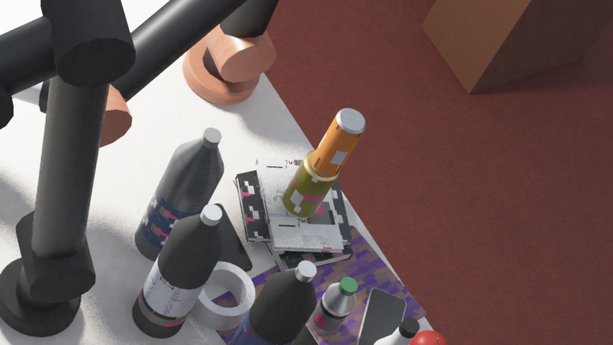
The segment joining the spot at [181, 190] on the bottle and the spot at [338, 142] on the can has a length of 28 cm.
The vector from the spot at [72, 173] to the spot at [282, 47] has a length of 195 cm.
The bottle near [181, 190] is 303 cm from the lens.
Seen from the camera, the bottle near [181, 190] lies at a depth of 303 cm.
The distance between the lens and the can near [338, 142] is 313 cm.
